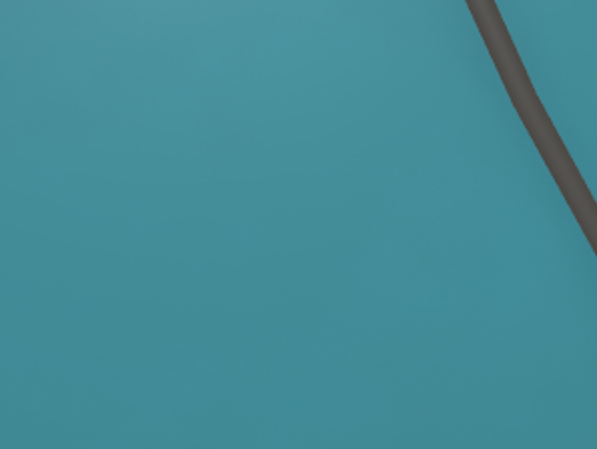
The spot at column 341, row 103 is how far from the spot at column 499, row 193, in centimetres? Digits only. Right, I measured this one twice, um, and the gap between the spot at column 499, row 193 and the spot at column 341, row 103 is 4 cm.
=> 4
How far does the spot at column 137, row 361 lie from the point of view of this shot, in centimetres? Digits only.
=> 19.7
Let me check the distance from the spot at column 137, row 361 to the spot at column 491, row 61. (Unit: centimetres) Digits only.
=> 10.3
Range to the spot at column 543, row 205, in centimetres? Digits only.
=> 18.1
